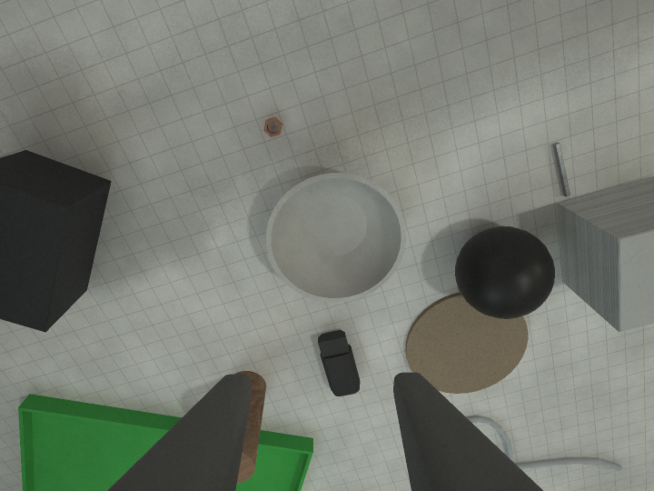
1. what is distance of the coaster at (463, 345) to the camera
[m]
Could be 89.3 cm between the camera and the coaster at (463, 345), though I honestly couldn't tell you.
0.313 m.
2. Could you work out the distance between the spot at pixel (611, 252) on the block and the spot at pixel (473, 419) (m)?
0.182 m.
